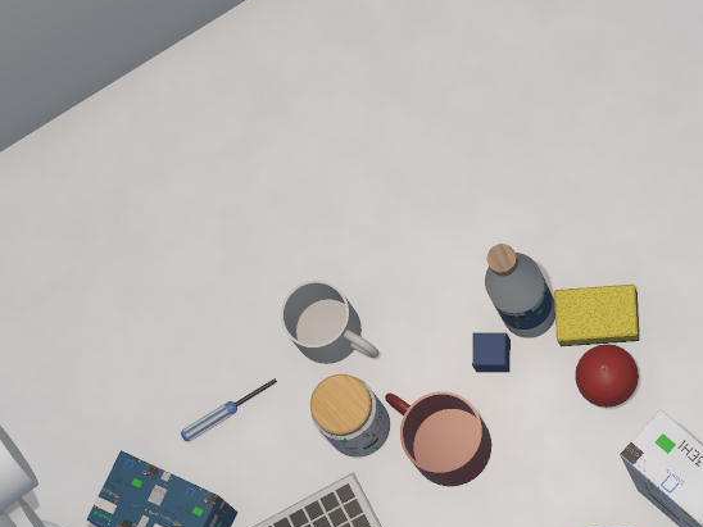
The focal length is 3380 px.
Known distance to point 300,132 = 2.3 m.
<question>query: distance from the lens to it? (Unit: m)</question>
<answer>2.3 m</answer>
